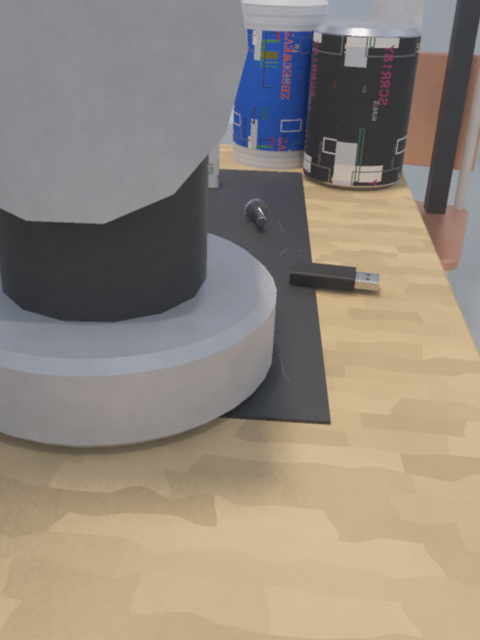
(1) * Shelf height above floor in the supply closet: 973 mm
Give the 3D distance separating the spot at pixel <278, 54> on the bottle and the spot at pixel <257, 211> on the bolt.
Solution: 155 mm
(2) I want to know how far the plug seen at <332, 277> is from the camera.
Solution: 351 mm
